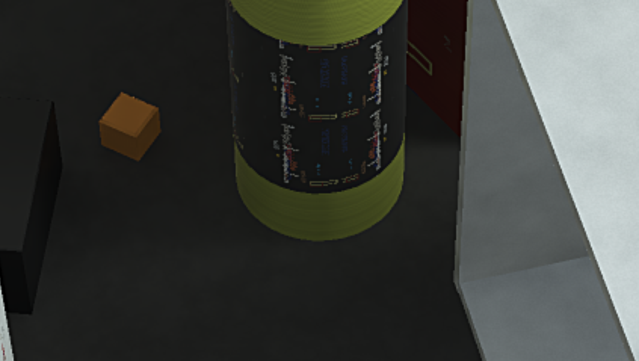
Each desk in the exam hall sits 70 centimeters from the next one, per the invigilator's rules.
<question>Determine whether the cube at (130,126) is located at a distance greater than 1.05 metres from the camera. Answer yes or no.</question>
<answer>yes</answer>
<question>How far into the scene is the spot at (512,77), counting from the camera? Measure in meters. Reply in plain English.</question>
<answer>That's 1.25 metres.</answer>
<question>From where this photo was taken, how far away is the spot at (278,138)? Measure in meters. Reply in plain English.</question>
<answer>It's 1.34 metres away.</answer>
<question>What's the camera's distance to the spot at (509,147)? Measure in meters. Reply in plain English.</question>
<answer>About 1.3 metres.</answer>
